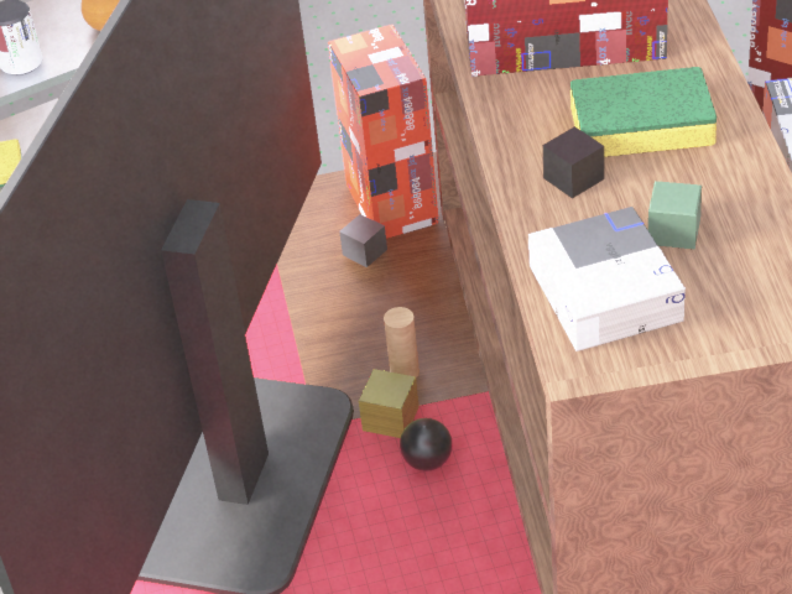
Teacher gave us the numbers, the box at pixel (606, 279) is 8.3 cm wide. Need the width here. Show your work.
True size = 8.3 cm (given)
Answer: 8.3 cm
